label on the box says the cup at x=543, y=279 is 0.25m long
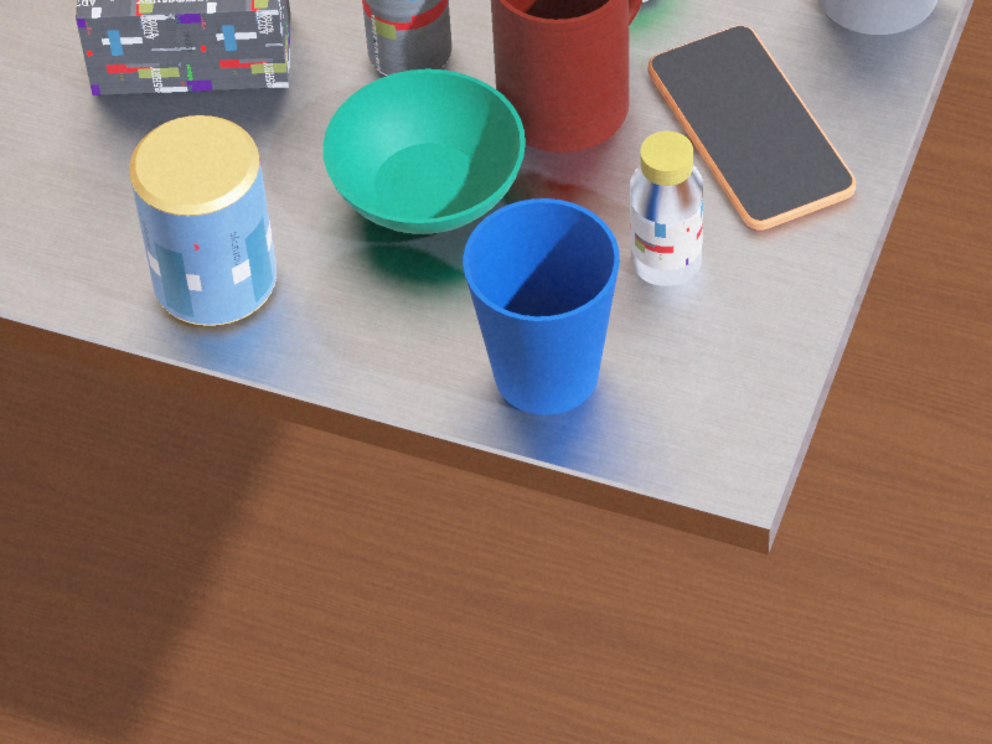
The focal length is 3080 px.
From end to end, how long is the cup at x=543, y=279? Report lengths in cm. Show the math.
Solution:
Physical size ~ 25.0 cm (given)
Answer: 25.0 cm
